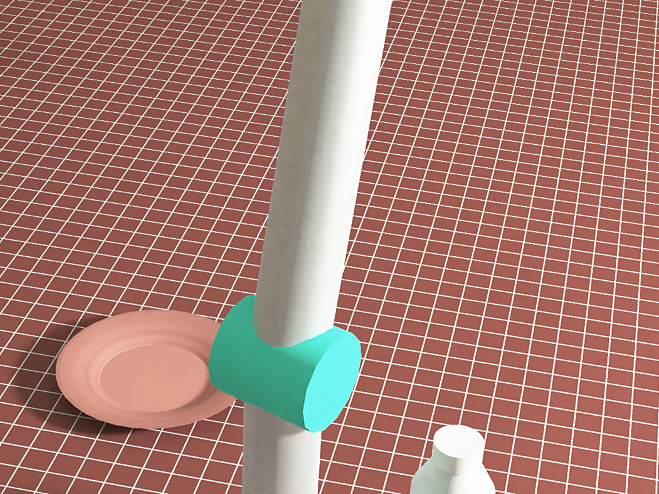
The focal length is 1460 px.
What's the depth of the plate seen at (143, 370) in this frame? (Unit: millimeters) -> 1095 millimeters
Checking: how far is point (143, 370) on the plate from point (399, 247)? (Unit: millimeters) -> 277 millimeters
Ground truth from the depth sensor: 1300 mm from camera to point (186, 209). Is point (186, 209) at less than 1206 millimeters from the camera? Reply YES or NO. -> NO
